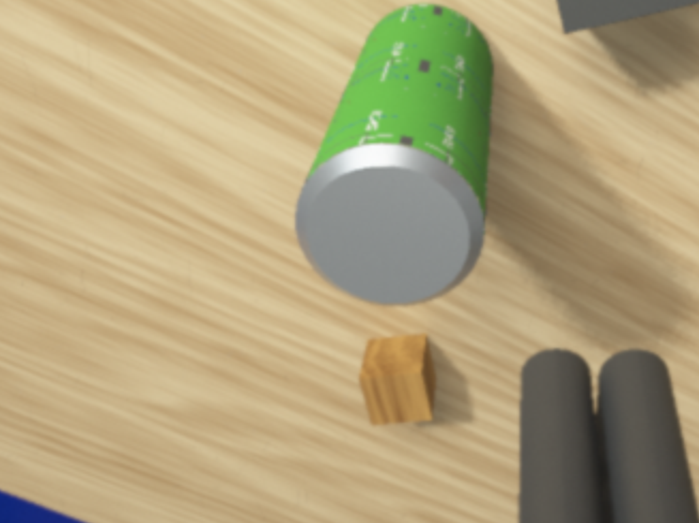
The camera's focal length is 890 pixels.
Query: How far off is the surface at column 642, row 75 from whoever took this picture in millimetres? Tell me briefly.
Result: Depth: 344mm.
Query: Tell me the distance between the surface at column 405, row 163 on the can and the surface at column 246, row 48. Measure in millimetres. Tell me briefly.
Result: Just about 156mm.
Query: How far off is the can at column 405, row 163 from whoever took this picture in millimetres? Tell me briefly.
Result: It's roughly 235mm from the lens.
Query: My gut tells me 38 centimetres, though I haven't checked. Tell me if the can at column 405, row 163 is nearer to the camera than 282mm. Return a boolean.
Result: true
